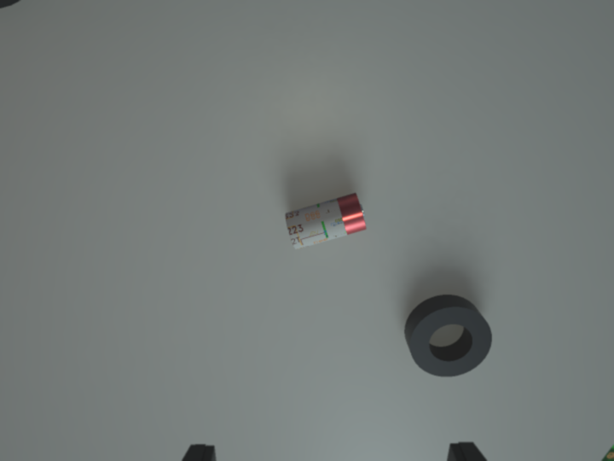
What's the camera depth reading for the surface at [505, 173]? 29.1 cm
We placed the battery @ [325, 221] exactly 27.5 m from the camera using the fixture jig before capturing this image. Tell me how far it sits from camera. I think there's been a mix-up: it looks like 27.5 cm, not 27.5 m.
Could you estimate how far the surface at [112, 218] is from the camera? 30.1 cm
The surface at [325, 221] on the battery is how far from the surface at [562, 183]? 16.8 cm
